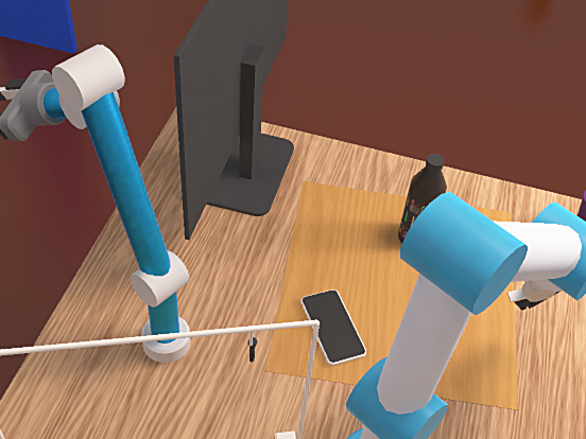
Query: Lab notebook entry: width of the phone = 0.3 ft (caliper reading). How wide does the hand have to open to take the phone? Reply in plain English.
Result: It's 0.3 ft.
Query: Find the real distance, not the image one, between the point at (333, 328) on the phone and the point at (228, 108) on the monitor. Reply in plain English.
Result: It comes to 1.9 ft.
